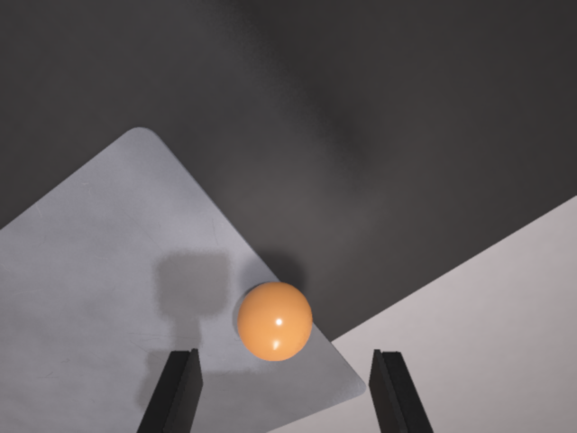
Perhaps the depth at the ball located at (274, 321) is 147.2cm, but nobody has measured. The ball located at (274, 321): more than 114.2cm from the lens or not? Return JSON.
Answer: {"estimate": false}
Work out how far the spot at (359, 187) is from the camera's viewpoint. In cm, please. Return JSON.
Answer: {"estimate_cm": 16.7}
